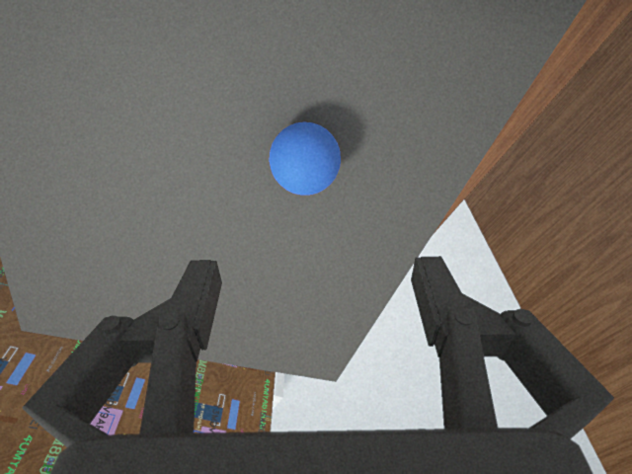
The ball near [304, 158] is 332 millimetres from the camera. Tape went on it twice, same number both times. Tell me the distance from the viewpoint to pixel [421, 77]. 350 millimetres
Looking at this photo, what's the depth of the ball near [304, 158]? 332 millimetres
